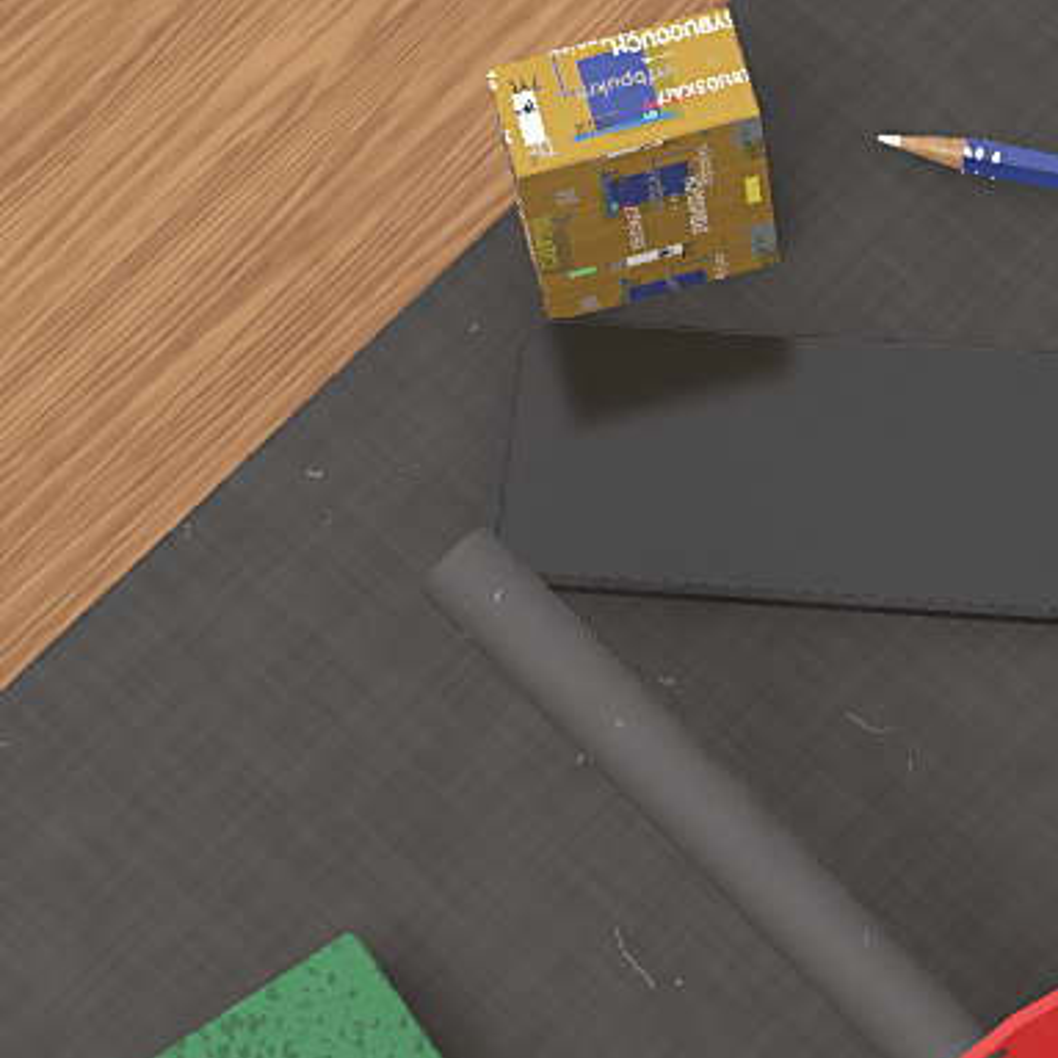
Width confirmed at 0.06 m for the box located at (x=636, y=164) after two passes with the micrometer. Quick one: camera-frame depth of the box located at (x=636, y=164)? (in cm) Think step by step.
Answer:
Real size ≈ 6.0 cm (as stated)
Opposite edges: (518, 195), (761, 132)
Apparent size = √((761 − 518)² + (195 − 132)²) = 251 px
Focal length ≈ 5190 px
Depth = focal length × real size / apparent size = 5190 × 6.0 / 251 = 124.1 cm
